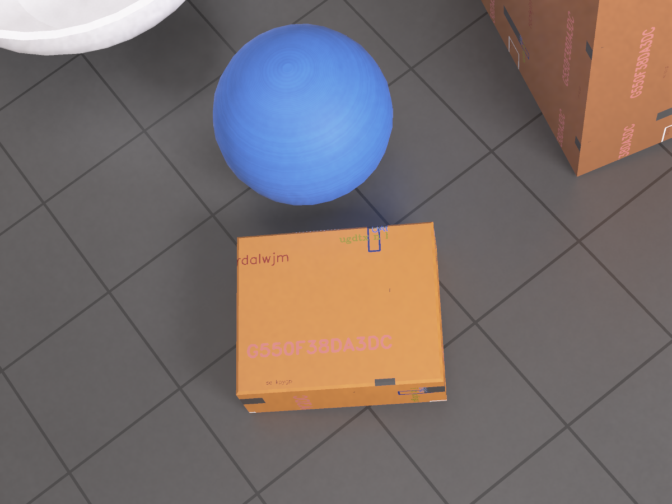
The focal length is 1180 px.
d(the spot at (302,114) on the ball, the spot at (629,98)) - 0.096 m
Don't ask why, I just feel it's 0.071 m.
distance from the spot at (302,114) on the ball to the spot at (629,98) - 0.096 m
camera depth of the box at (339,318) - 0.35 m
